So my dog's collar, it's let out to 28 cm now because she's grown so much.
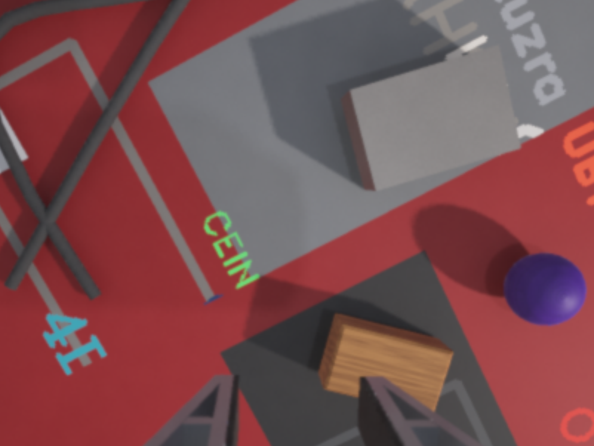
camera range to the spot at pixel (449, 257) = 20.9 cm
